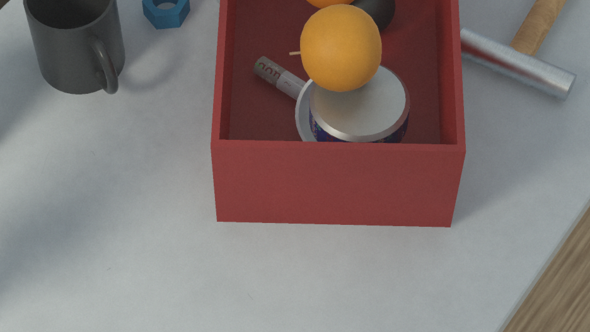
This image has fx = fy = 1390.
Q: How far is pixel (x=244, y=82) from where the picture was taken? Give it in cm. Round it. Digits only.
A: 127
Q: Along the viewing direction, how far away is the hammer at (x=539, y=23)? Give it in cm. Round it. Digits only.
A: 128
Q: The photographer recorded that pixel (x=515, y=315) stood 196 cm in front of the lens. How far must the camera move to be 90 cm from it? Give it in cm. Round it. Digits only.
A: 106
